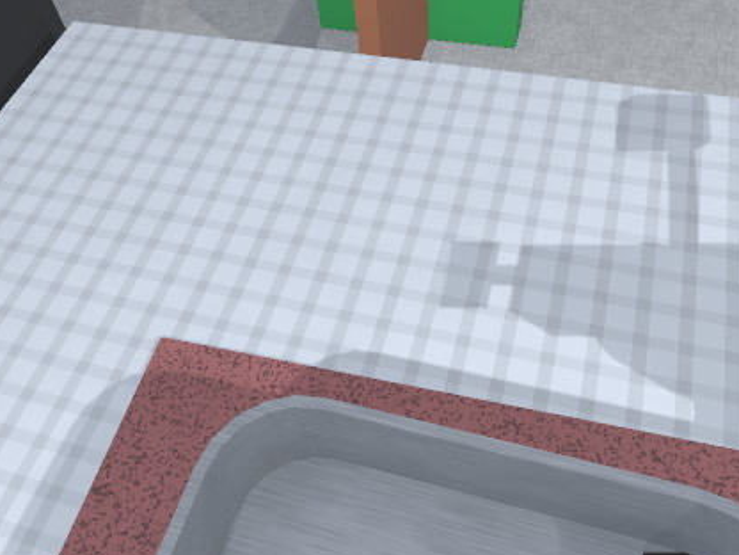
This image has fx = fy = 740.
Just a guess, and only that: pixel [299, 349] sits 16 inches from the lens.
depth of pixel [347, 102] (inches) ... 23.5
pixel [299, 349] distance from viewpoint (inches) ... 18.5
